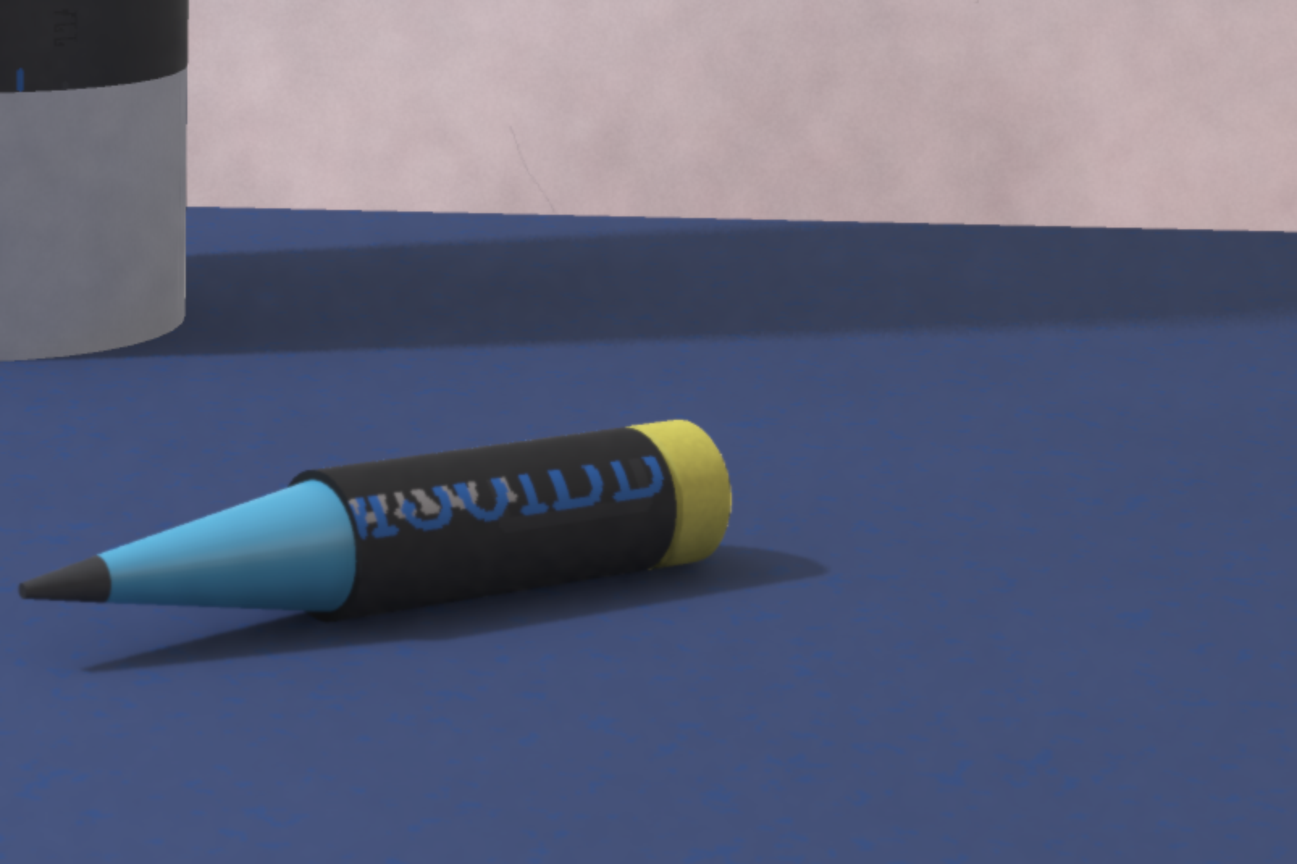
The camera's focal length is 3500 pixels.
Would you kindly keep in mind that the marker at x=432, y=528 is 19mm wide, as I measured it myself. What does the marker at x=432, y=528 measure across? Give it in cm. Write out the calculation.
Physical size = 1.9 cm (as stated)
There's nothing to calculate: the width is 1.9 cm.
